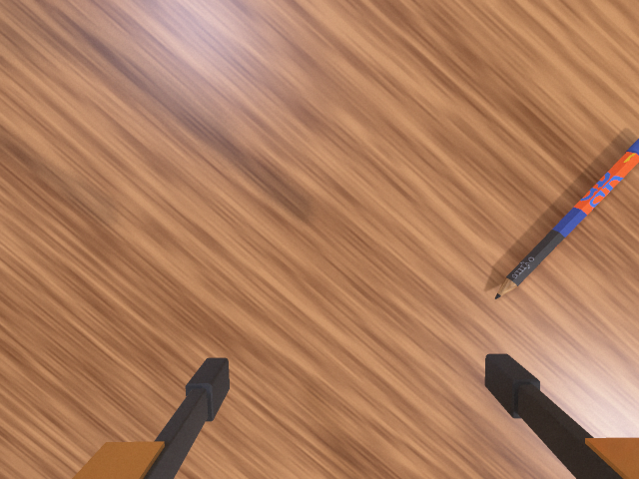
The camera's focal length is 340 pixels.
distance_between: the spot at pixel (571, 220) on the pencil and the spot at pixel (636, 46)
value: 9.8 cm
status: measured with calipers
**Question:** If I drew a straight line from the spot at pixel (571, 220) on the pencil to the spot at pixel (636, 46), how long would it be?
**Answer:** 9.8 cm

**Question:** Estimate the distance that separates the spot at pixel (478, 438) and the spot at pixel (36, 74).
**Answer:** 33.4 cm

